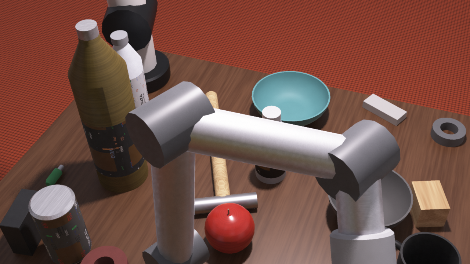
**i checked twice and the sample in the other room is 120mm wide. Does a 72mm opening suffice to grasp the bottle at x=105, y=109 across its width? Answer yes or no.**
no

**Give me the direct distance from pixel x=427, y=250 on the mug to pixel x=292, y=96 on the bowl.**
433mm

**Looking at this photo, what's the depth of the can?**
800mm

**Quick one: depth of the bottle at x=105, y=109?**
845mm

